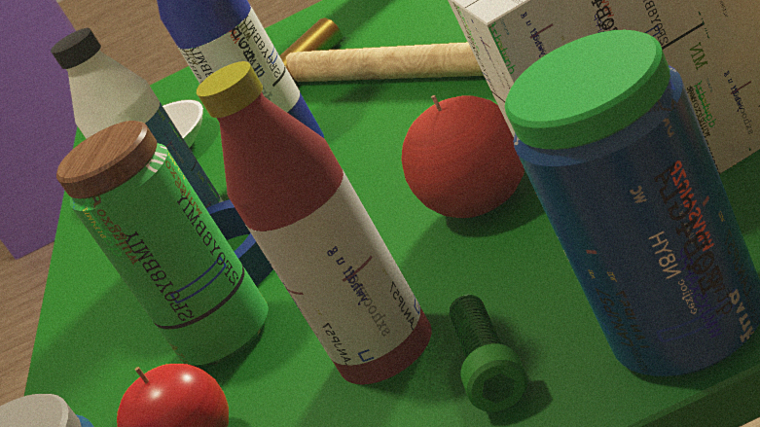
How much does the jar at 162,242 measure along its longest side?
About 15.4 cm, I think.
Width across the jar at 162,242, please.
That'd be about 6.1 cm.
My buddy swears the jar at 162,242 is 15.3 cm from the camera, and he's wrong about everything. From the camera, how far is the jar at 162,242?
Around 75.8 cm.
